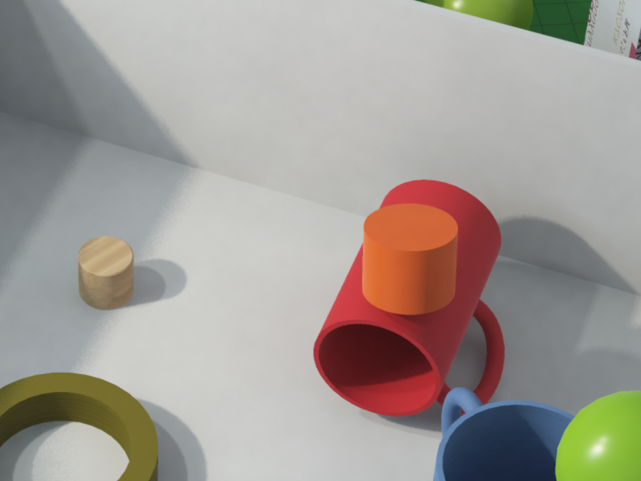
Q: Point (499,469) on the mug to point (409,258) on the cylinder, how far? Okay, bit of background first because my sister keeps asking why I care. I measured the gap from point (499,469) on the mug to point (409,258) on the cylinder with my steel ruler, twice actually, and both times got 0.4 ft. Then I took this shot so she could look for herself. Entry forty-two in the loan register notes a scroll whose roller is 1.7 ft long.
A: 0.4 ft
